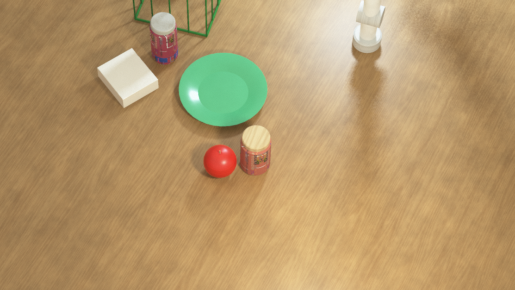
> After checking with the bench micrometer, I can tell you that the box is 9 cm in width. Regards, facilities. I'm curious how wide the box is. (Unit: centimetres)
9 cm
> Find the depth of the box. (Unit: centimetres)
The depth is 269 cm.
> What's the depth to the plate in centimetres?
271 cm from the camera.
